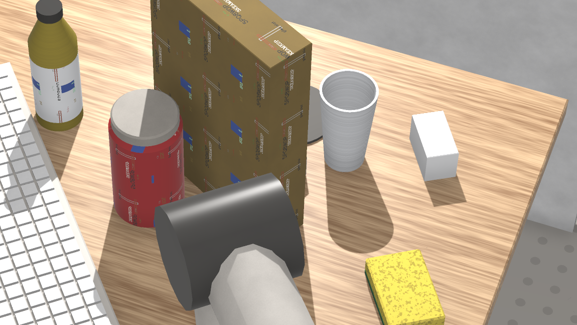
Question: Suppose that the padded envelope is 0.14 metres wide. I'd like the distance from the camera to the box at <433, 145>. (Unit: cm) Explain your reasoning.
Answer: True size ≈ 4.9 cm
Edge pixels: (414, 152), (453, 139)
Size in the image = √((453 - 414)² + (152 - 139)²) = 41 px
Focal length ≈ 1800 px
Depth = focal length · true size / size in the image = 1800 · 4.9 / 41 = 215.1 cm
